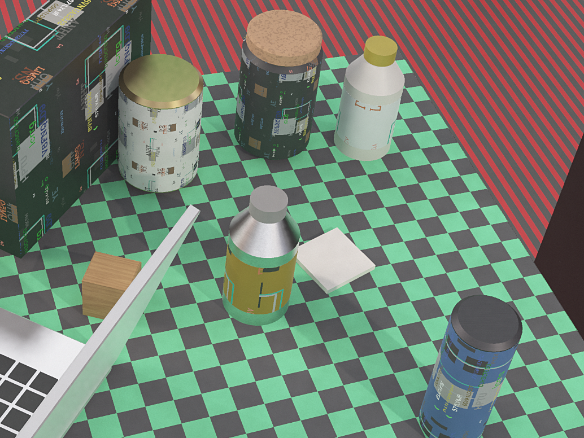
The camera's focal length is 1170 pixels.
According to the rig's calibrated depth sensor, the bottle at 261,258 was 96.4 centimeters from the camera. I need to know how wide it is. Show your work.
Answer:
Depth: about 96.4 cm (as stated)
Edges: (226, 251), (296, 259)
Size in pixels = sqrt((296 - 226)^2 + (259 - 251)^2) = 70 px
Actual size = depth * size in pixels / focal length = 96.4 * 70 / 1170 = 5.8 cm
